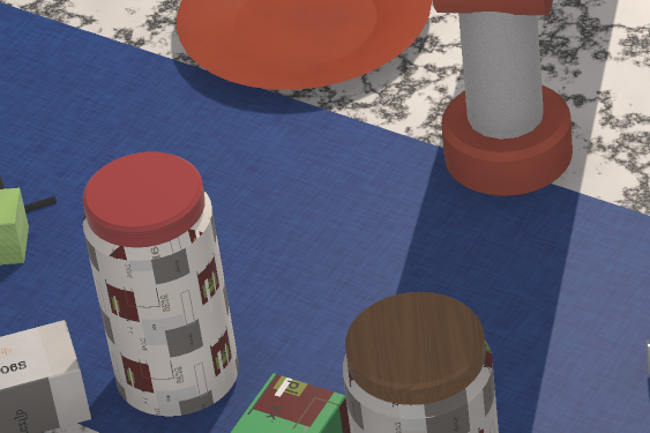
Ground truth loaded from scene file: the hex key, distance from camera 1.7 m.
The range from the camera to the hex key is 1.7 m.
